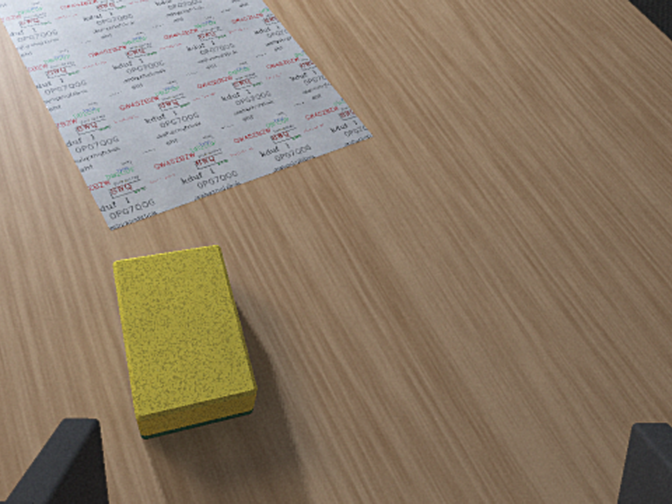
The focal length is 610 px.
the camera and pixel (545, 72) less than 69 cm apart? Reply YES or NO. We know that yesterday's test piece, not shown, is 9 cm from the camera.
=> YES.
